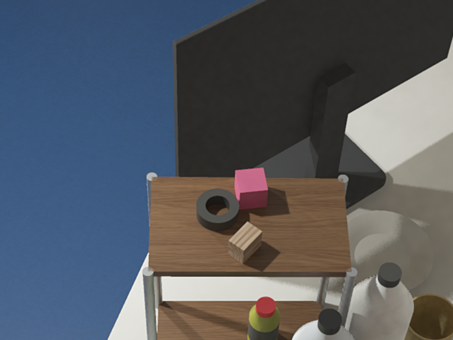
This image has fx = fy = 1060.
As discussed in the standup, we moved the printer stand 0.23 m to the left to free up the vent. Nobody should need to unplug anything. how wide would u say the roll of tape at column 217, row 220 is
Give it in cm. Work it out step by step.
Depth ≈ 137.0 cm
Opposite edges: (196, 209), (238, 209)
Apparent span = 238 - 196 = 42 px
Physical span = depth × apparent span / focal length = 137.0 × 42 / 1060 = 5.4 cm
